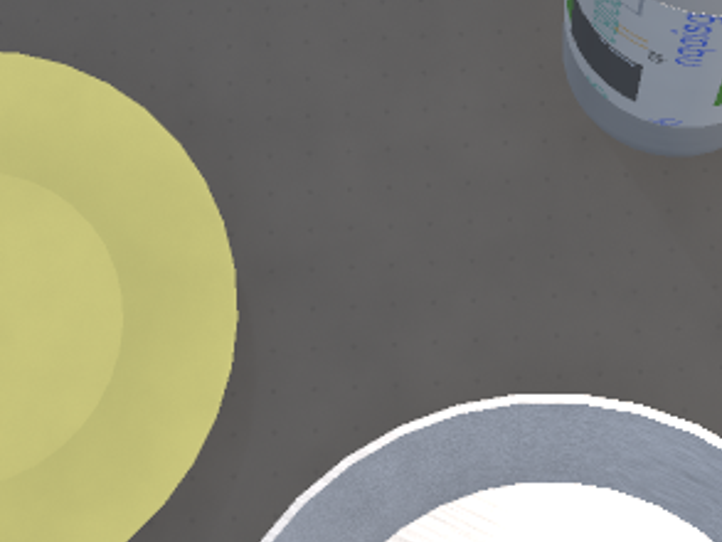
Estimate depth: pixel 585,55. I'd say 568 mm.
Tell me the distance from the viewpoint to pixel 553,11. It's 635 mm away.
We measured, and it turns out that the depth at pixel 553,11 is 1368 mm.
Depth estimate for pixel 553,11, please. 1368 mm.
